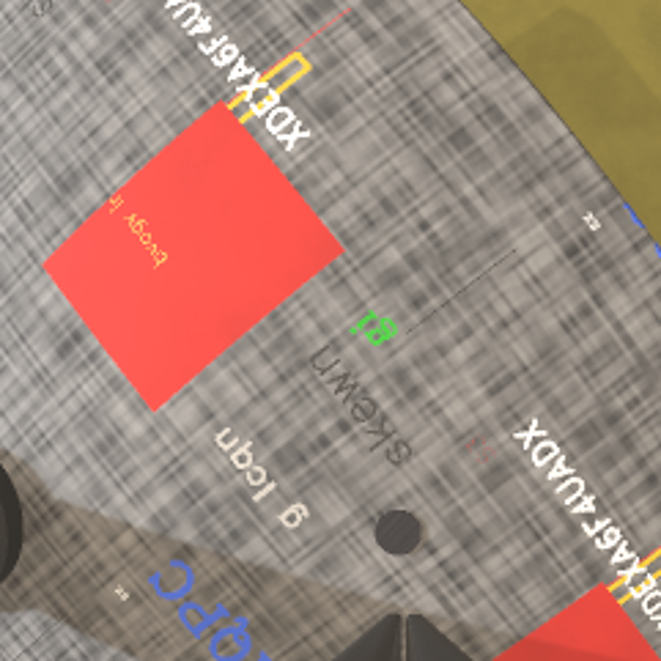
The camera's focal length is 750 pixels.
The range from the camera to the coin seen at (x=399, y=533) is 33.3 centimetres.
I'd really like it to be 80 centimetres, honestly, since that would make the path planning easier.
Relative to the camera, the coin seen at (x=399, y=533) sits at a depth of 33.3 centimetres.
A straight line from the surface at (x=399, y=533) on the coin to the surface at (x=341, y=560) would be 3.1 centimetres long.
